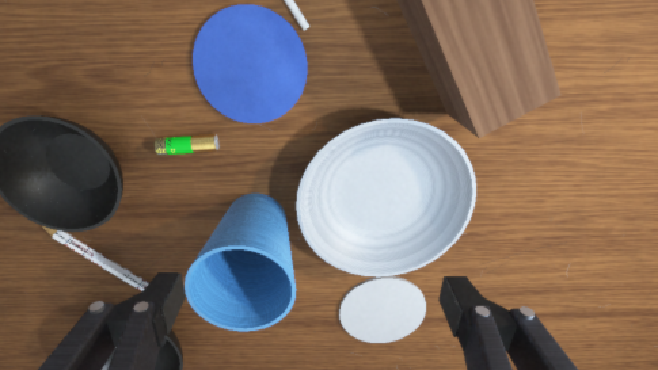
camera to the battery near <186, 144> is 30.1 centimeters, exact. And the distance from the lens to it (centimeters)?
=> 30.1 centimeters
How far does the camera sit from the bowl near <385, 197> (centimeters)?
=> roughly 34.5 centimeters
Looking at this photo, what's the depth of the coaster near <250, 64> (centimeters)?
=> roughly 28.7 centimeters
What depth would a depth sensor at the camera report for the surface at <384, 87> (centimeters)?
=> roughly 30.5 centimeters
